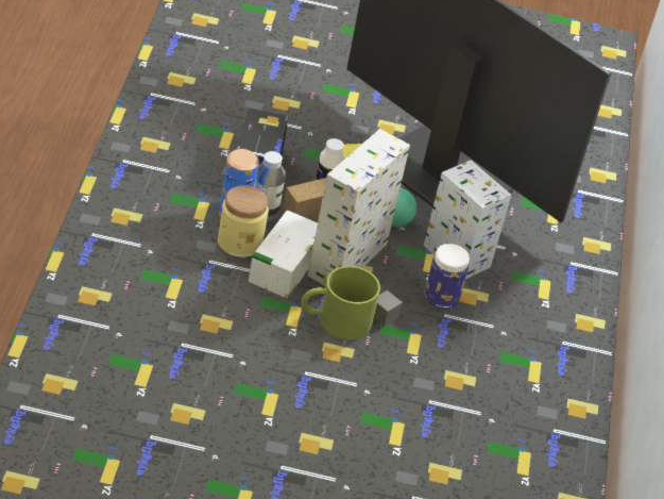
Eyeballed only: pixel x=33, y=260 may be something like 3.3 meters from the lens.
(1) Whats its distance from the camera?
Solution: About 4.14 meters
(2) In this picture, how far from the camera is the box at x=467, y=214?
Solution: About 2.89 meters
